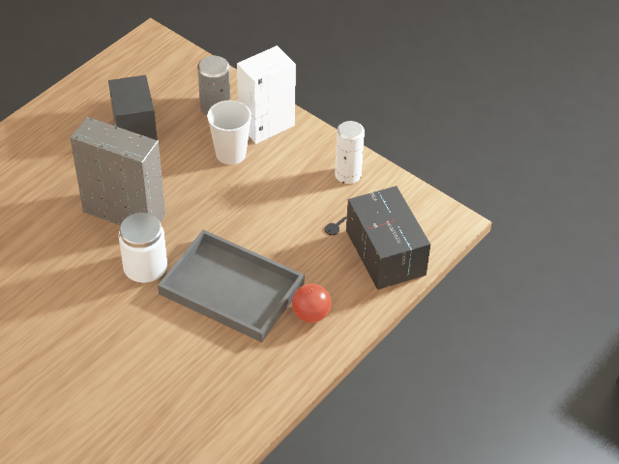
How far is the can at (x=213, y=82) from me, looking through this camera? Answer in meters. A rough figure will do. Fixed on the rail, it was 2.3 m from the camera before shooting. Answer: 2.3
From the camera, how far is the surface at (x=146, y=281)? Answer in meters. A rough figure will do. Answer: 2.1
